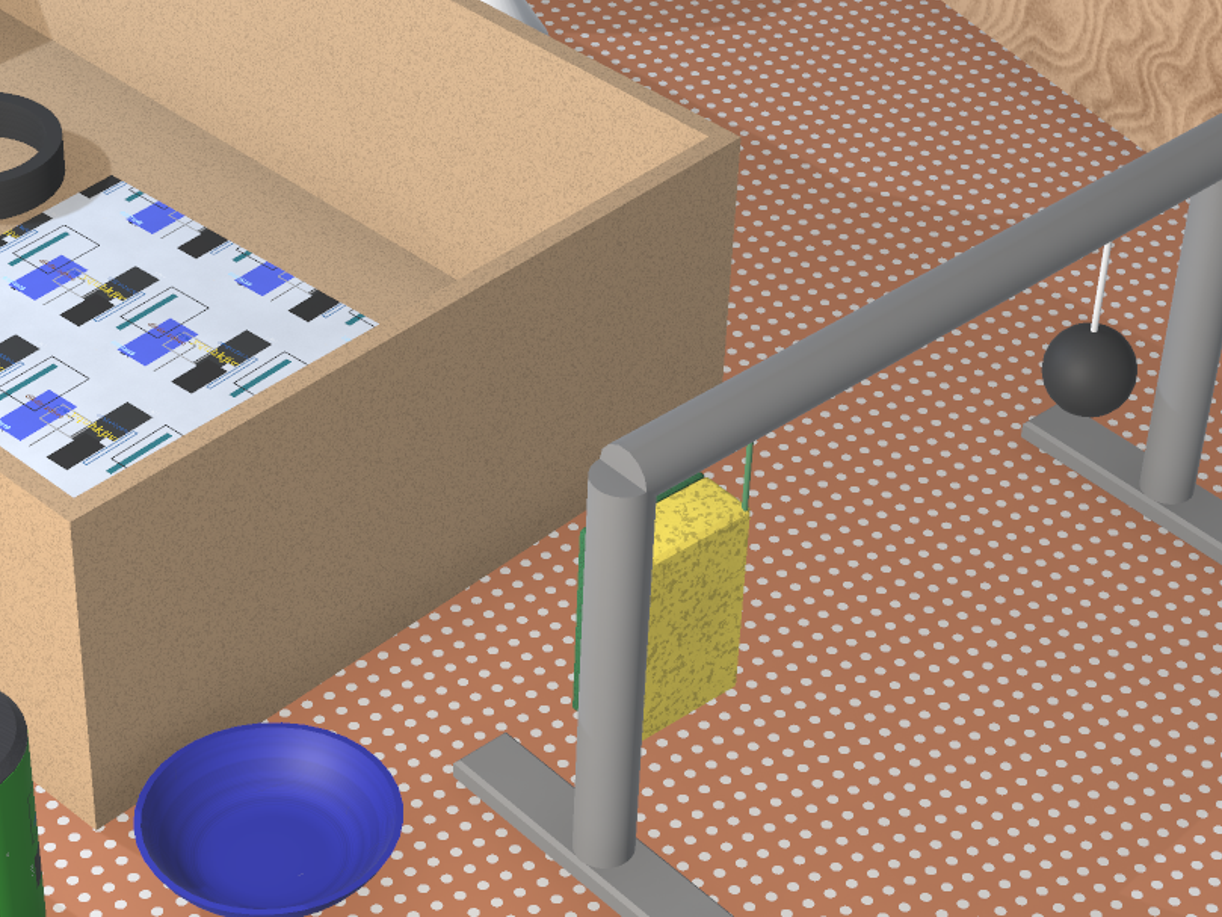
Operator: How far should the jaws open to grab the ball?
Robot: Approximately 4 cm.
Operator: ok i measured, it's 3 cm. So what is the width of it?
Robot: That's given as 3 cm.
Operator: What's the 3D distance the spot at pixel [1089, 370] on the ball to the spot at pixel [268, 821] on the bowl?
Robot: 30 cm
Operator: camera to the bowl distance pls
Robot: 97 cm from the camera.
